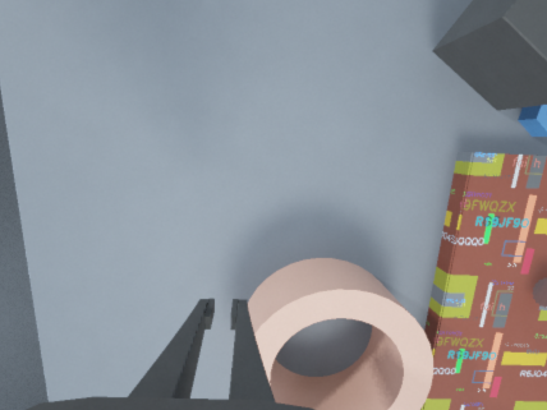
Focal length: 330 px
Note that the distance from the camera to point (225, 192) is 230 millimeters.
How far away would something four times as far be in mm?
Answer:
920 millimeters
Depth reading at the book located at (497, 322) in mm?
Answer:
249 millimeters
